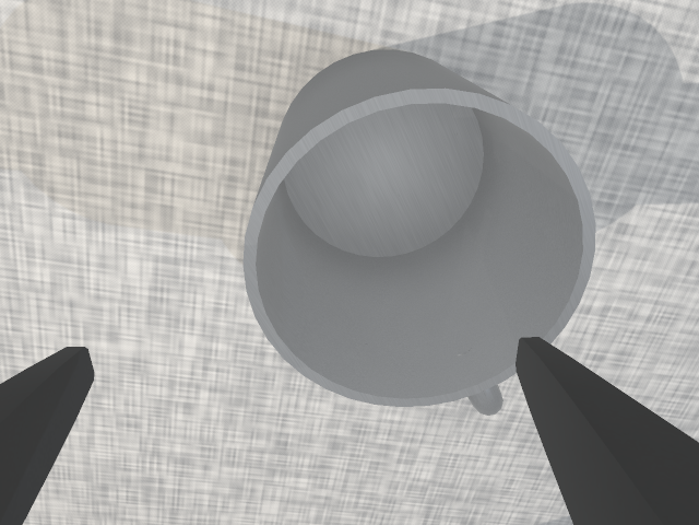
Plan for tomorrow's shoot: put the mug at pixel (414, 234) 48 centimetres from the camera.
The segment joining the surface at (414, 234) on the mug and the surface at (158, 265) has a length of 11 centimetres.
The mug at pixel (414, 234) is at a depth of 22.3 centimetres.
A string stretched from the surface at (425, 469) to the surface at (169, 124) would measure 21.7 centimetres.
